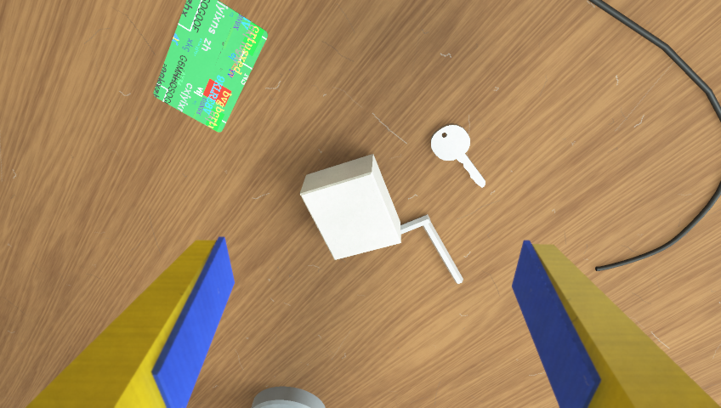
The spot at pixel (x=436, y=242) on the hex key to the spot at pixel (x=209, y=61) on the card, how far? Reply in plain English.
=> Going straight from the spot at pixel (x=436, y=242) on the hex key to the spot at pixel (x=209, y=61) on the card covers 224 millimetres.
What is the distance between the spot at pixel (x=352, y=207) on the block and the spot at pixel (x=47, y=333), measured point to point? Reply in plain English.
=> The direct distance between the spot at pixel (x=352, y=207) on the block and the spot at pixel (x=47, y=333) works out to 397 millimetres.
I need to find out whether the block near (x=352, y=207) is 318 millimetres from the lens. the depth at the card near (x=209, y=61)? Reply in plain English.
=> The card near (x=209, y=61) sits 293 millimetres from the camera.
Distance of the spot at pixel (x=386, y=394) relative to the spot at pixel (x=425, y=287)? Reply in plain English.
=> The spot at pixel (x=425, y=287) and the spot at pixel (x=386, y=394) are 174 millimetres apart.
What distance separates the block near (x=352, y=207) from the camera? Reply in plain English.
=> The block near (x=352, y=207) is at a depth of 316 millimetres.
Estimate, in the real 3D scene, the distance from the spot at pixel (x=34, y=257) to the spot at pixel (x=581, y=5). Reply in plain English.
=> As the crow flies, the spot at pixel (x=34, y=257) to the spot at pixel (x=581, y=5) is 503 millimetres.
